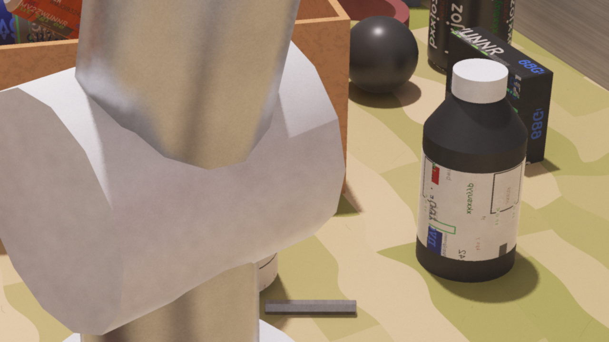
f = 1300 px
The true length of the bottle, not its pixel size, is 5 in.
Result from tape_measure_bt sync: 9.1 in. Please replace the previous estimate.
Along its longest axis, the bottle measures 9.1 in.
